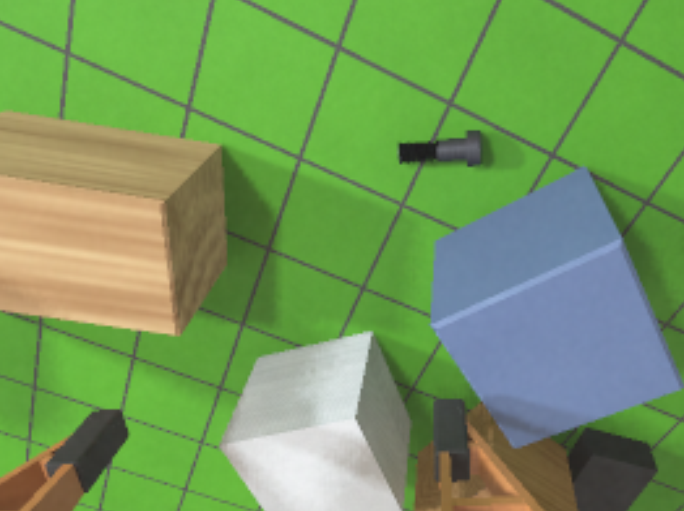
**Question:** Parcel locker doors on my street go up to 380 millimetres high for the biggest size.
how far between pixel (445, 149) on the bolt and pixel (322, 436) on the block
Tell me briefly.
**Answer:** Pixel (445, 149) on the bolt and pixel (322, 436) on the block are 87 millimetres apart.

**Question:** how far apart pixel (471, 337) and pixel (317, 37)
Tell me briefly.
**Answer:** From pixel (471, 337) to pixel (317, 37) it is 86 millimetres.

